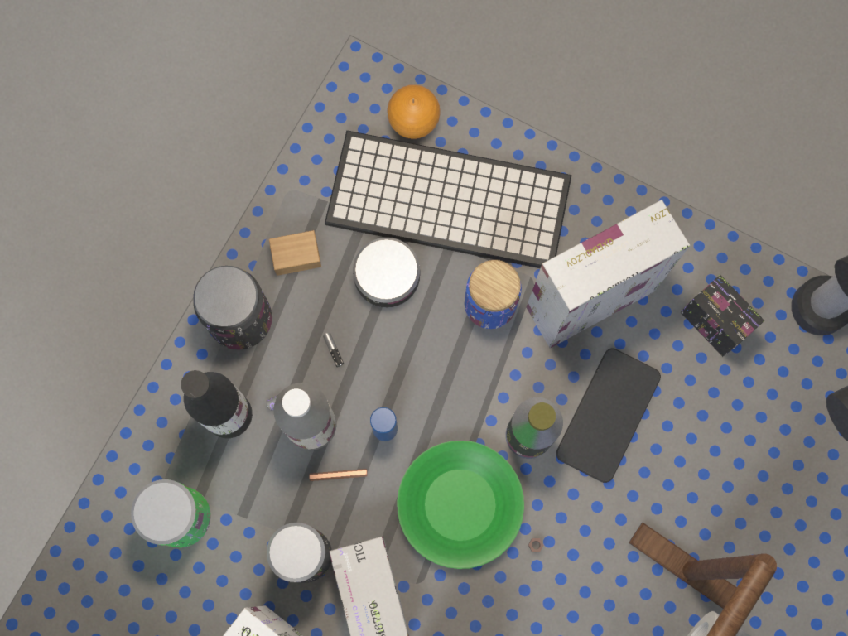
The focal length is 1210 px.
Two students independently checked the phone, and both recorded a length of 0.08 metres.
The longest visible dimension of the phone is 0.08 metres.
